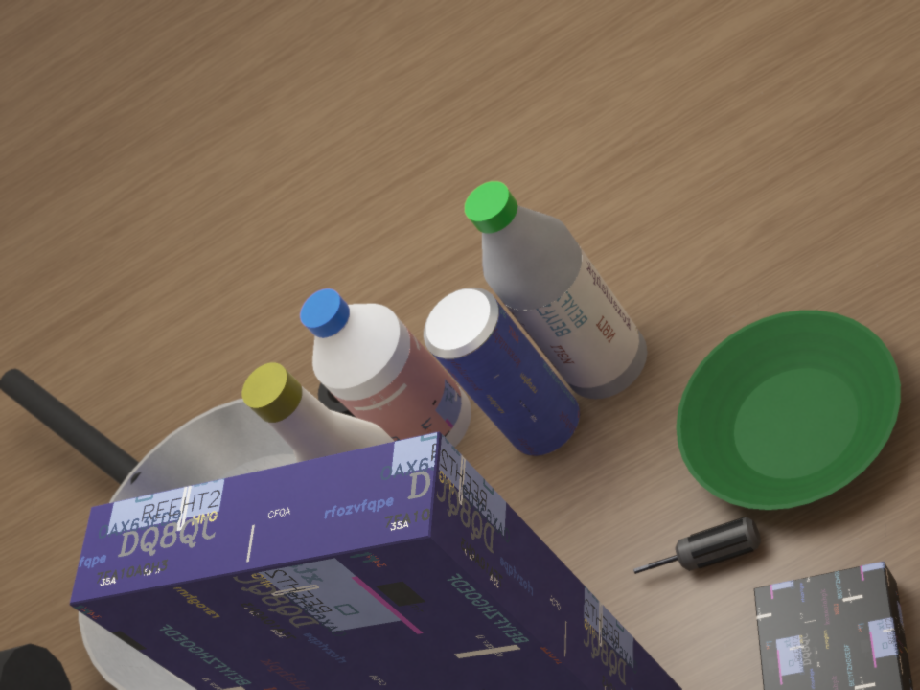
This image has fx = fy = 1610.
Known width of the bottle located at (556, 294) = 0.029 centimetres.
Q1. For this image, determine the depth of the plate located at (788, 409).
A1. 101.8 centimetres

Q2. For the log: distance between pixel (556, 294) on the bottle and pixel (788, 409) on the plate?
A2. 16.4 centimetres

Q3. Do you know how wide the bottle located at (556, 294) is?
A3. 0.029 centimetres can't be right. It looks like about 6 centimetres.

